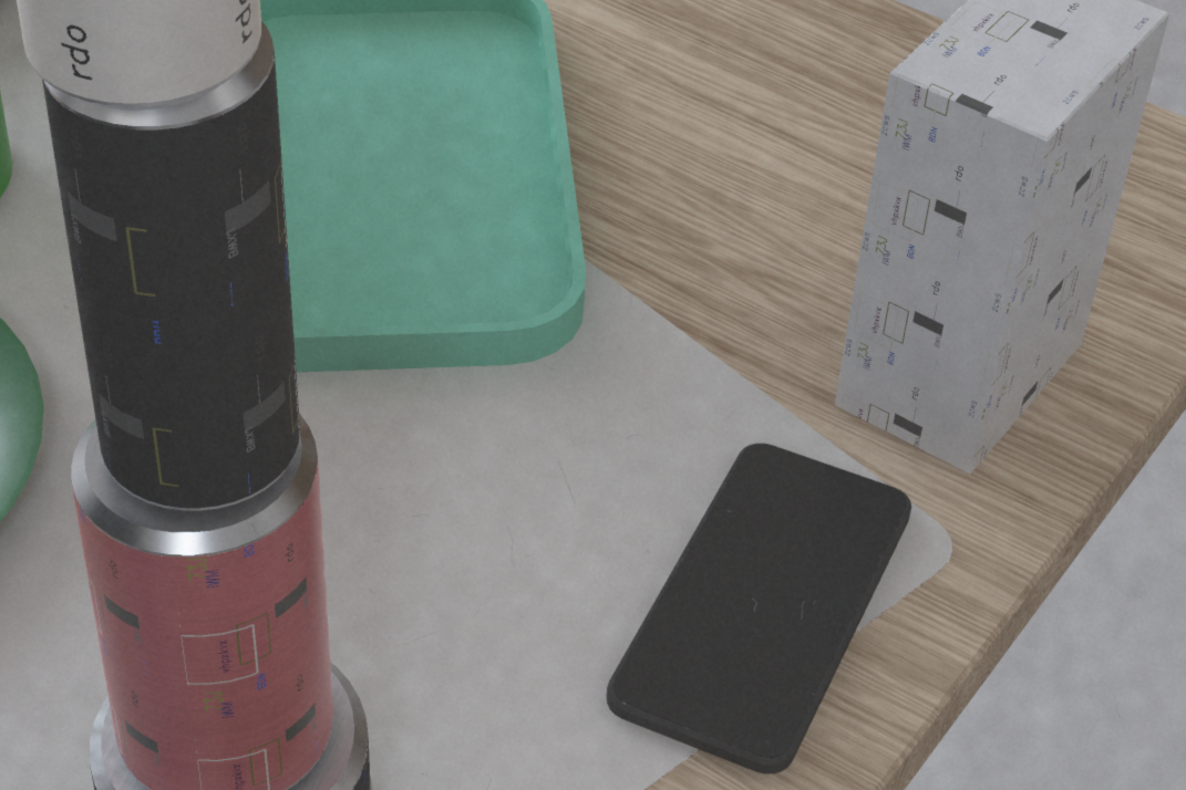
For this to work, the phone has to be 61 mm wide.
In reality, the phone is 68 mm wide.
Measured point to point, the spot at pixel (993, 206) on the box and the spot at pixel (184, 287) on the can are 354 mm apart.
